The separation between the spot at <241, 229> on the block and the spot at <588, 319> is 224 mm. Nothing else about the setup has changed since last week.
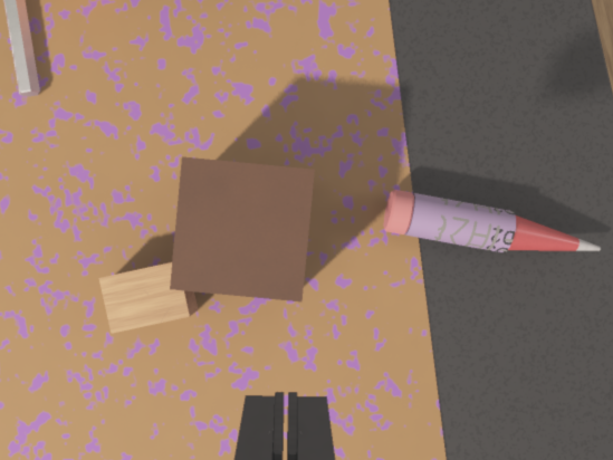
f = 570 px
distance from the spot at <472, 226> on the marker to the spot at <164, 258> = 183 mm
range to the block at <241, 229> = 281 mm
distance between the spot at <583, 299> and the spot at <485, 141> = 115 mm
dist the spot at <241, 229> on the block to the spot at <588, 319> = 224 mm
